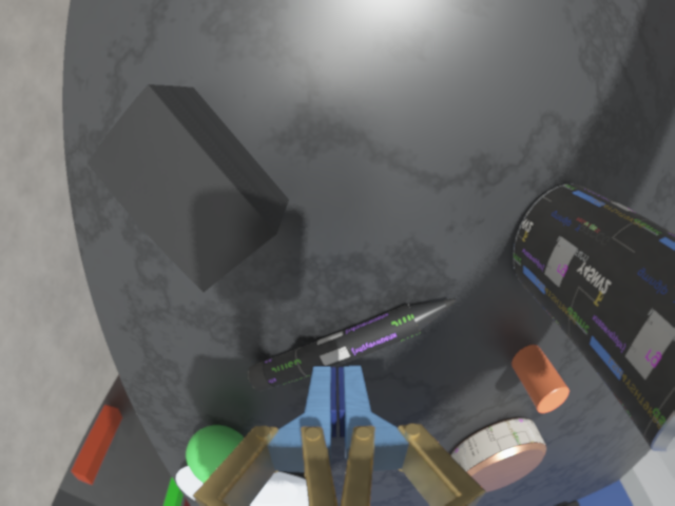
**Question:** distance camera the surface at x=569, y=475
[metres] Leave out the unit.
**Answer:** 0.333

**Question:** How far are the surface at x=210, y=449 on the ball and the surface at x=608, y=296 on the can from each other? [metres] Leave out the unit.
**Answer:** 0.229

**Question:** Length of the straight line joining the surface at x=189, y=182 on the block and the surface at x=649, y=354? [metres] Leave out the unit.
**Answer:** 0.155

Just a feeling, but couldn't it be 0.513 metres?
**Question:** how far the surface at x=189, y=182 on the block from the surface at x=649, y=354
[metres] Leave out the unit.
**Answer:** 0.155

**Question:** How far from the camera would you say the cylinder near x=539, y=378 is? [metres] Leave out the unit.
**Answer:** 0.164

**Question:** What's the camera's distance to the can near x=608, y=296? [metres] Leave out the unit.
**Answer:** 0.086

